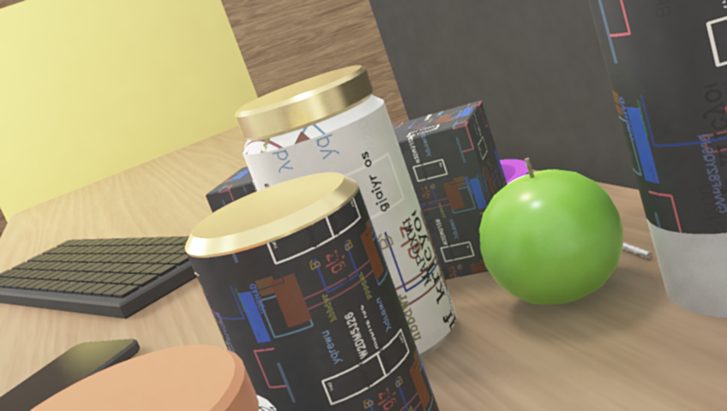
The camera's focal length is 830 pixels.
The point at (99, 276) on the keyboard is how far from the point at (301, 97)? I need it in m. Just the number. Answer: 0.444
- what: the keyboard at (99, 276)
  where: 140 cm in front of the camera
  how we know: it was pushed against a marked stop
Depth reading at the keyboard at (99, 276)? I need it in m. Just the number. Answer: 1.4
